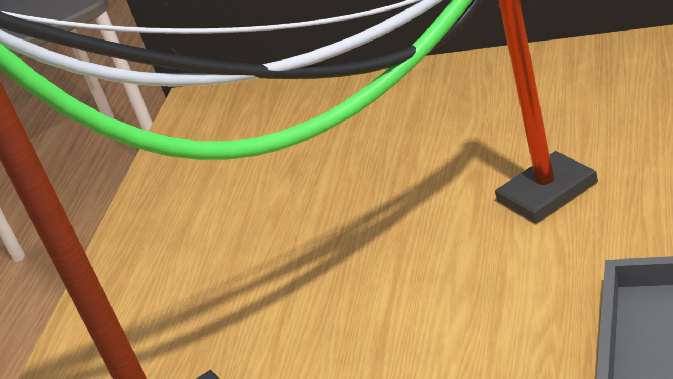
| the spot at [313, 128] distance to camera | 34 inches |
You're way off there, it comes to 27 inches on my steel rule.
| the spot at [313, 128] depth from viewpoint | 27 inches |
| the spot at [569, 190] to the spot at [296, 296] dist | 8 inches |
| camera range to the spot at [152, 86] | 98 inches |
